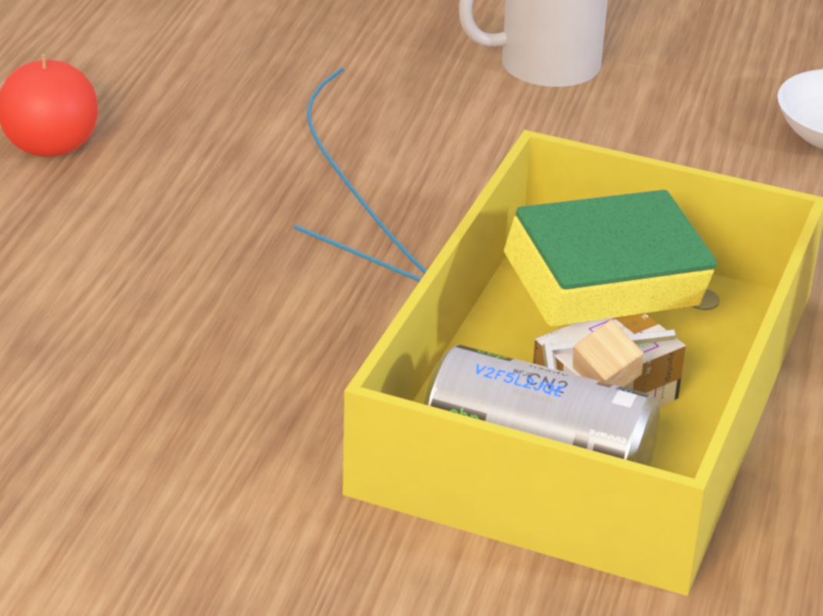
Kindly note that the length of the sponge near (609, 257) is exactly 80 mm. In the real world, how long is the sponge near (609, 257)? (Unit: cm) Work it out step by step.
Physical size: about 8.0 cm (given)
There's nothing to calculate: the length is 8.0 cm.
